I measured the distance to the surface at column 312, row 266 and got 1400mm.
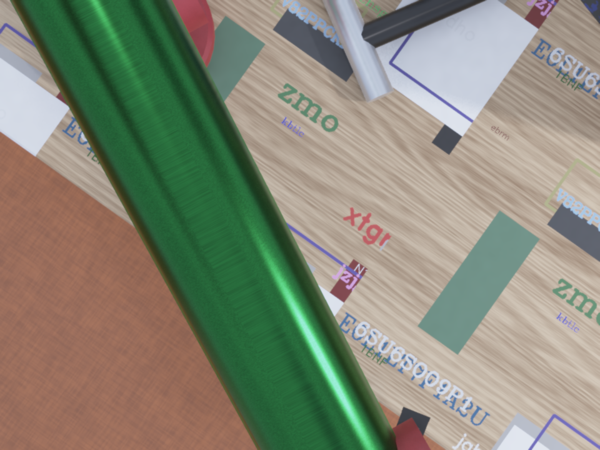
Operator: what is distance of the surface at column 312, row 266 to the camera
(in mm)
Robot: 1400
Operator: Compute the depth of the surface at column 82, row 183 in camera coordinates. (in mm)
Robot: 1403
